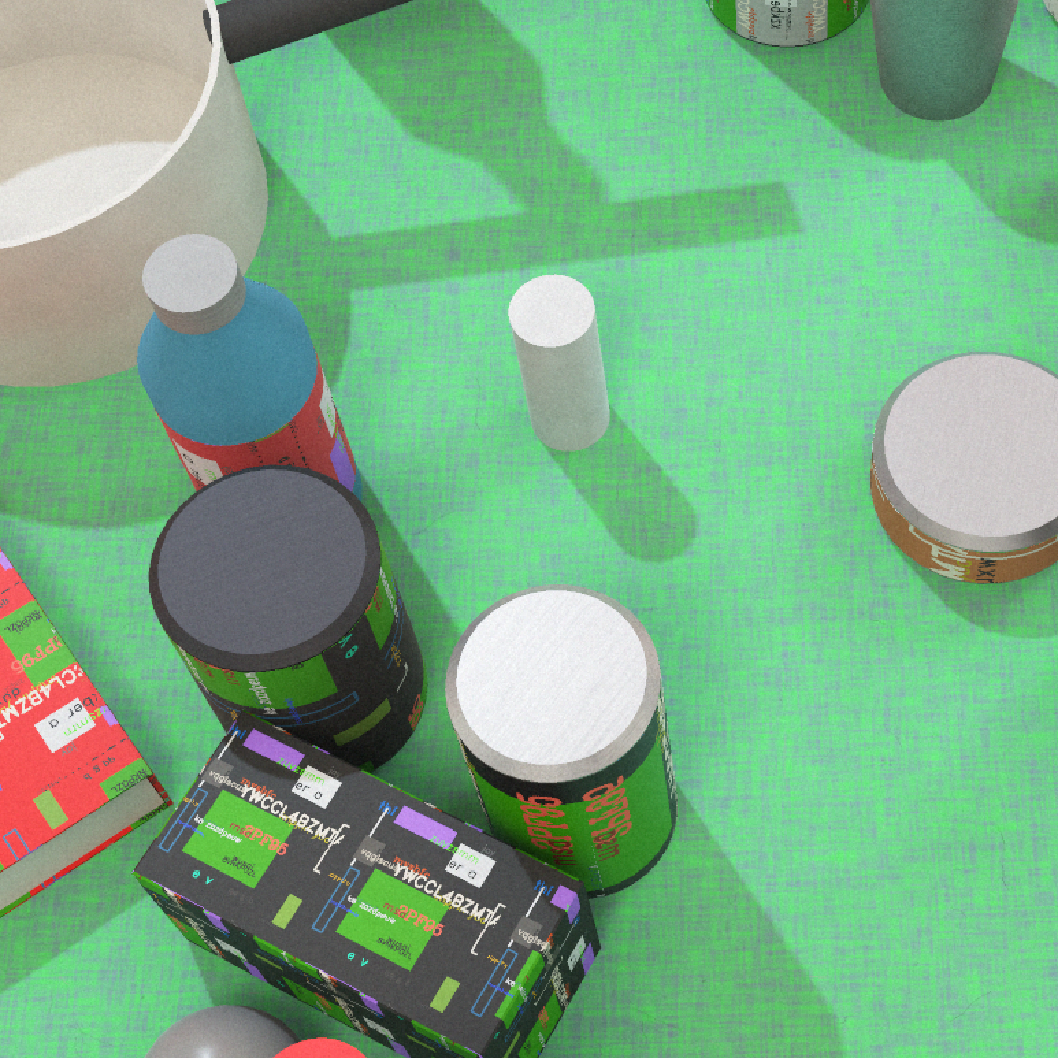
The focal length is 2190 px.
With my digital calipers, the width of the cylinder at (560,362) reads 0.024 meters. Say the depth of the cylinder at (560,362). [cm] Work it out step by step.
True span ≈ 2.4 cm (given)
Edge pixels: (521, 370), (601, 354)
Span in pixels = sqrt((601 - 521)^2 + (370 - 354)^2) = 82 px
Depth = focal length * true span / span in pixels = 2190 * 2.4 / 82 = 64.1 cm
